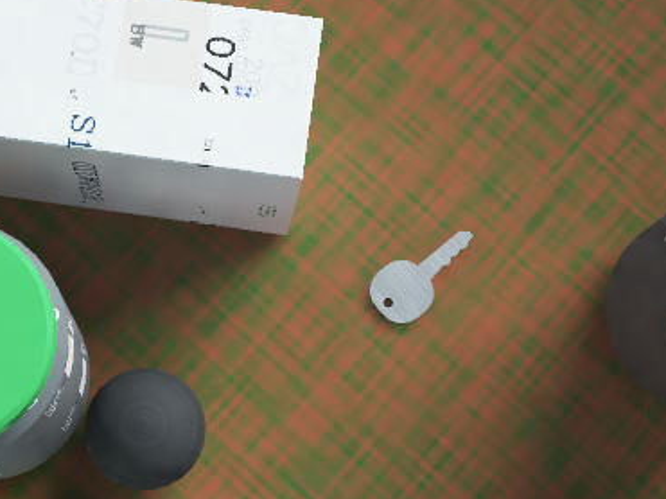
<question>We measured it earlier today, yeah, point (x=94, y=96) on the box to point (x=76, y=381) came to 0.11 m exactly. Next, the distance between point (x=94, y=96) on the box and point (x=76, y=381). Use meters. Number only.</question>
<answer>0.11</answer>
